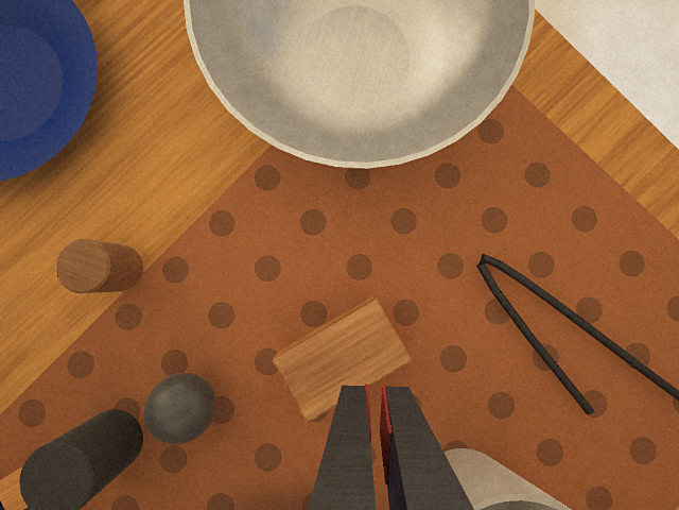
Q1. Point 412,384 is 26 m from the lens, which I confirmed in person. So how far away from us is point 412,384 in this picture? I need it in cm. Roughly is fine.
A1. About 26 centimetres, going by the photo. Is 26 m a typo?

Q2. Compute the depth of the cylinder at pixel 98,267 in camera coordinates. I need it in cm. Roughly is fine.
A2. Its depth is about 22 centimetres.

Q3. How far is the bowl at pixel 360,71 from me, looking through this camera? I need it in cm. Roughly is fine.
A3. That's 26 centimetres.

